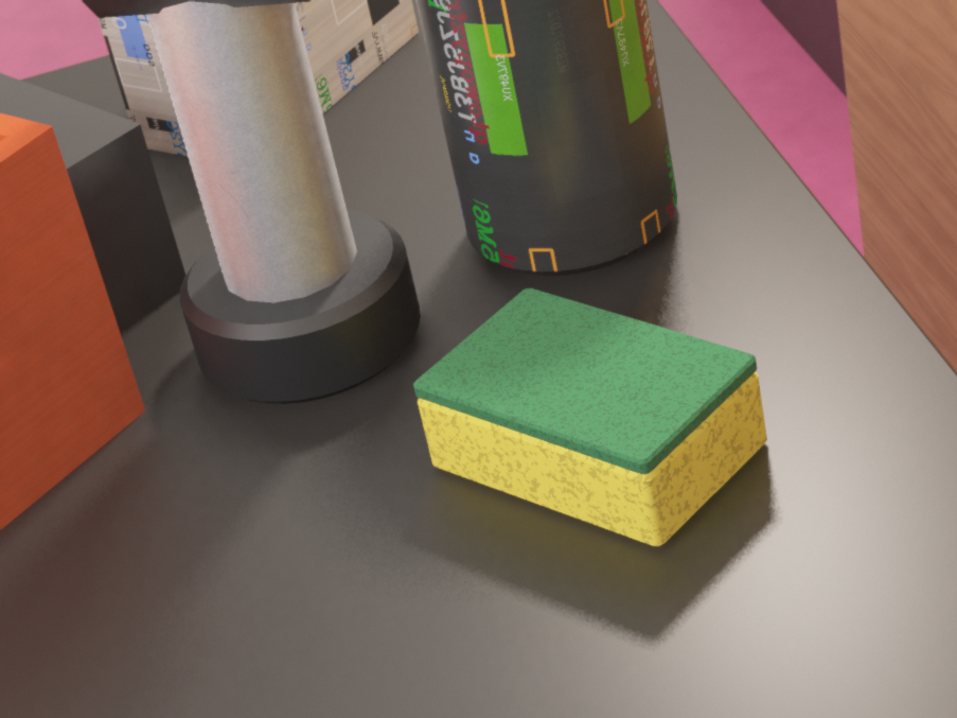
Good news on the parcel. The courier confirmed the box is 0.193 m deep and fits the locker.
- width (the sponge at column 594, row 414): 0.072 m
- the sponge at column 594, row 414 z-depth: 0.771 m
